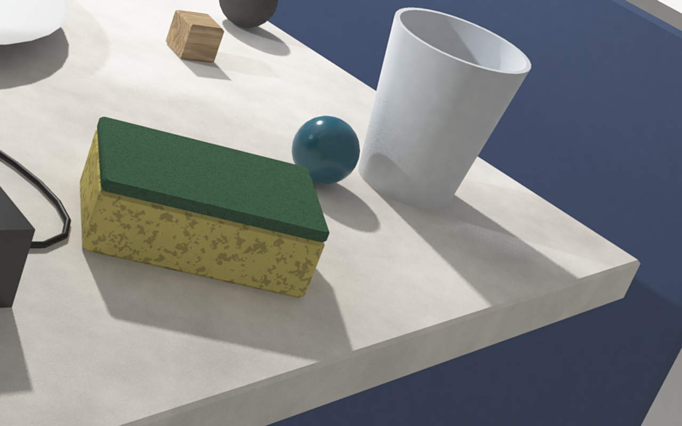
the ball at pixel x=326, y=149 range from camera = 845 mm.
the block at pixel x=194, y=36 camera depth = 965 mm.
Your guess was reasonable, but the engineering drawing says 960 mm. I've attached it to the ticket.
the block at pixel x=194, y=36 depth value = 960 mm.
